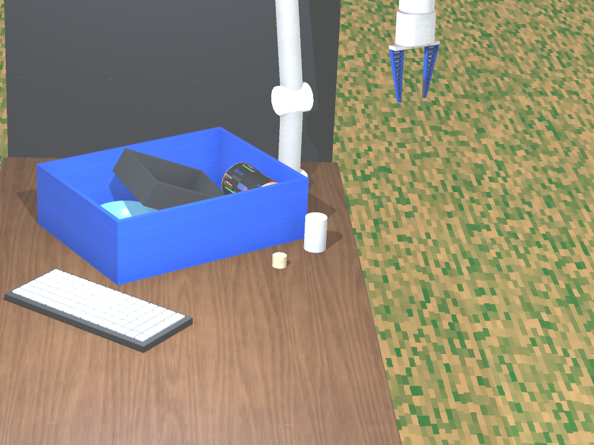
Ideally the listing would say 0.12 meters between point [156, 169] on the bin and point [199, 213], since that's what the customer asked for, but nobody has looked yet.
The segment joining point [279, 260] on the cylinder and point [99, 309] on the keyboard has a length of 0.37 meters.
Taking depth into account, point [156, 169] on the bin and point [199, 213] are 0.22 meters apart.
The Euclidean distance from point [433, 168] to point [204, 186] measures 2.31 meters.
